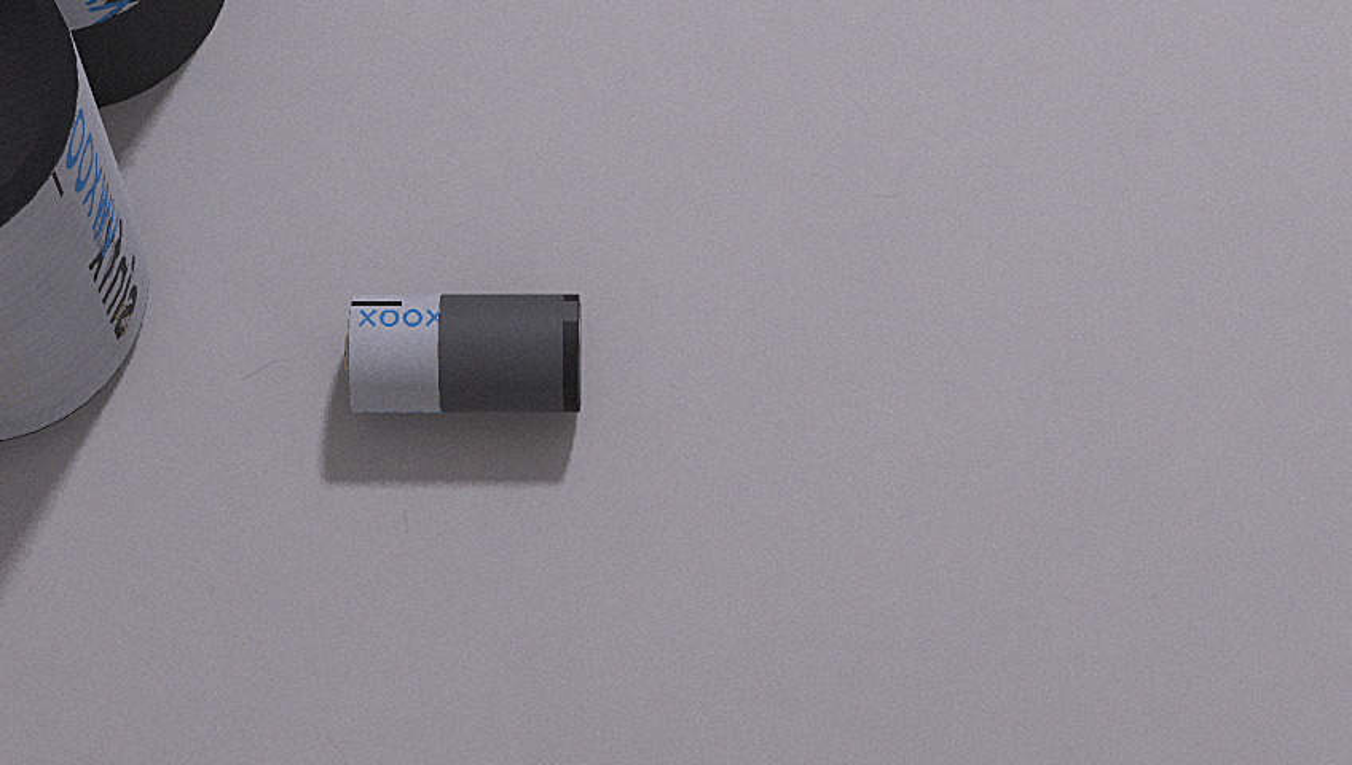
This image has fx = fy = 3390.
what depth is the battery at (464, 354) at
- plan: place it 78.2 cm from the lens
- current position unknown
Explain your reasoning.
Physical size ≈ 5.1 cm
Edge pixels: (345, 353), (581, 353)
Size in pixels = 581 - 345 = 236 px
Distance from the camera = focal length · physical size / size in pixels = 3390 · 5.1 / 236 = 73.3 cm
